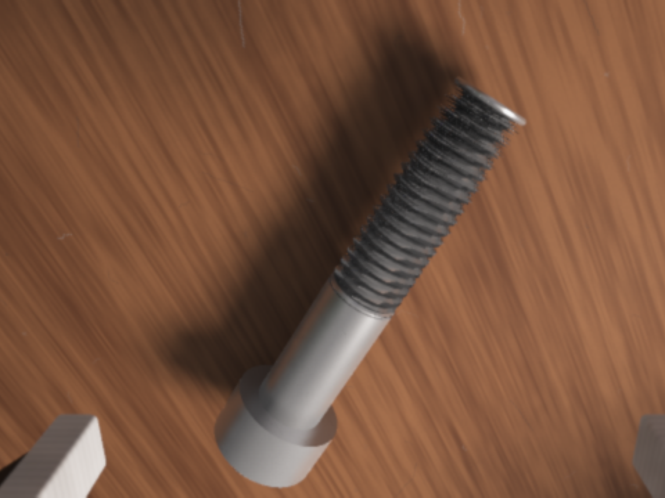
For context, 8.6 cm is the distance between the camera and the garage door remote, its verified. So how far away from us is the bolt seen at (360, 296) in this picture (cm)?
around 14.3 centimetres

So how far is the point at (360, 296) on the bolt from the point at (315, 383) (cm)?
around 2.7 centimetres

